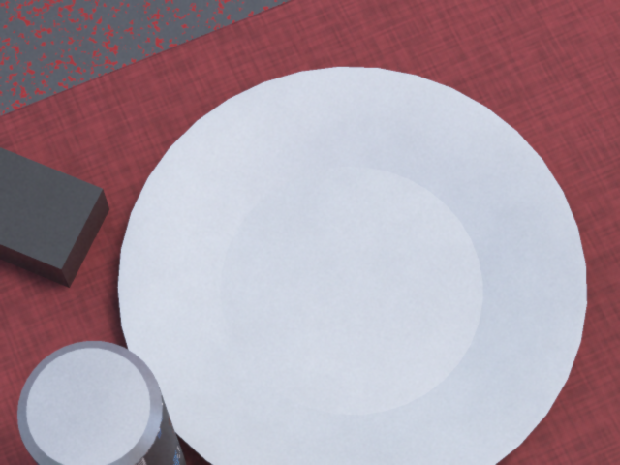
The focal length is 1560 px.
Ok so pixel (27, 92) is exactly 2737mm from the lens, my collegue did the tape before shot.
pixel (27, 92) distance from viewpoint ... 2737mm.
